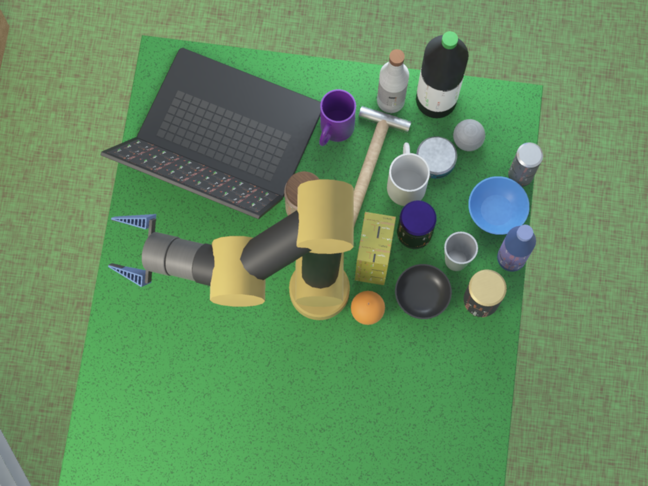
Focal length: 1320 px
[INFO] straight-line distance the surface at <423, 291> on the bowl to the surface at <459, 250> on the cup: 0.1 metres
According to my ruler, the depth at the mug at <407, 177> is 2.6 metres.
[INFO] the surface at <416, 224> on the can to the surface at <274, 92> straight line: 0.4 metres
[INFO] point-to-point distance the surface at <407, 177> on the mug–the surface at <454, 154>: 0.1 metres
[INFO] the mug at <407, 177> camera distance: 2.6 metres
